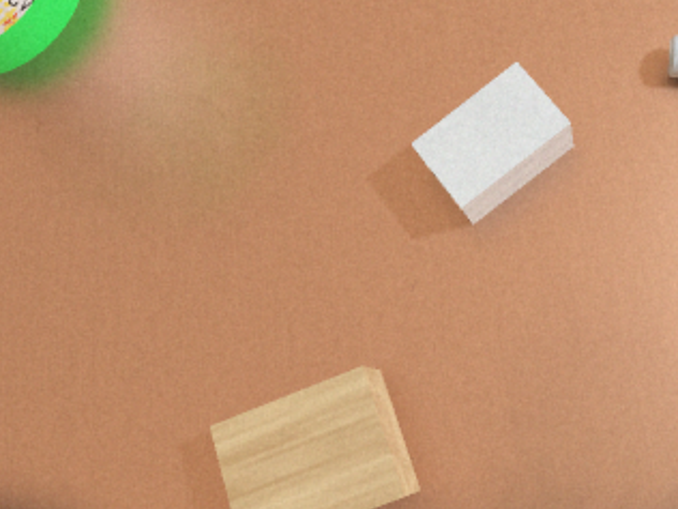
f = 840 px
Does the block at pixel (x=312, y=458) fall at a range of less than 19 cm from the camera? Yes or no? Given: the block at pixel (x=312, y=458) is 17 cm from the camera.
Yes
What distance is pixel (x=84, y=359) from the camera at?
20.6 cm from the camera.
